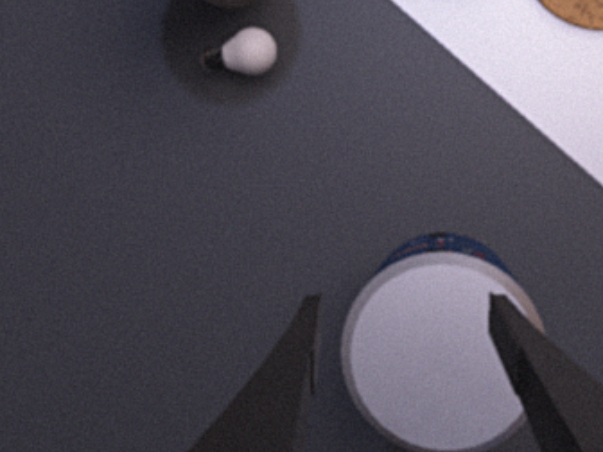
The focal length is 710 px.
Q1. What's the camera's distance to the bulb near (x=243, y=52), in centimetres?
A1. 34.7

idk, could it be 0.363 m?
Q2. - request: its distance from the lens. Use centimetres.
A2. 34.7

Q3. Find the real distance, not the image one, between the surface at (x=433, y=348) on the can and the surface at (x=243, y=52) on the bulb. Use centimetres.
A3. 17.8

